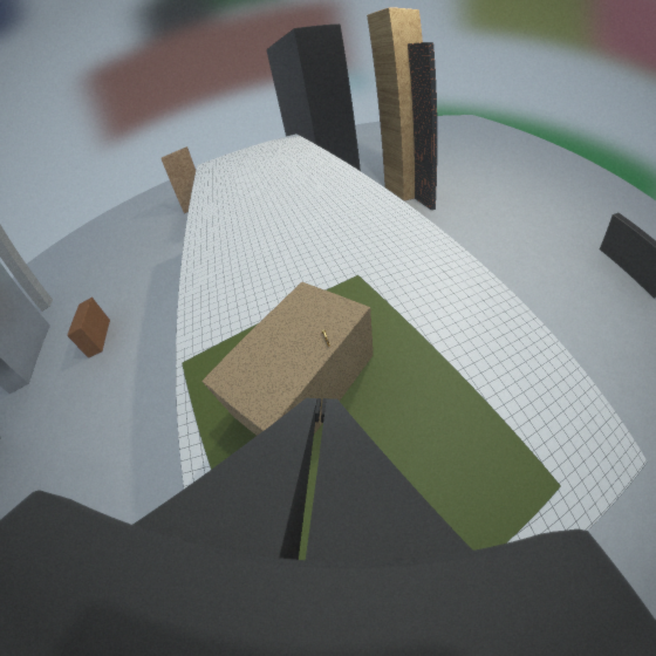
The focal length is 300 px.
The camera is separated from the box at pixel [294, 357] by 32.5 centimetres.
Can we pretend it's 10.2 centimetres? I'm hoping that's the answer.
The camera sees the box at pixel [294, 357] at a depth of 32.5 centimetres.
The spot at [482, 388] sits 36.9 centimetres from the camera.
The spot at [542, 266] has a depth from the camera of 137.7 centimetres.
